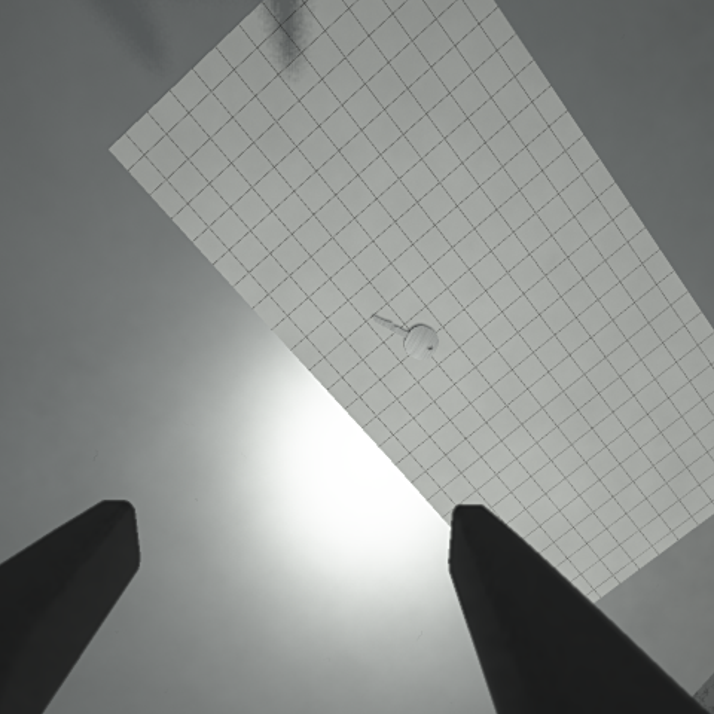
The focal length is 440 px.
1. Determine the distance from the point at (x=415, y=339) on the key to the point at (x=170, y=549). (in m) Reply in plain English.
Roughly 0.29 m in a straight line.
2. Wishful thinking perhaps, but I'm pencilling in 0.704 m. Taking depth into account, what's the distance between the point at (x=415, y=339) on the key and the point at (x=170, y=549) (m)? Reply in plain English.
Roughly 0.29 m in a straight line.
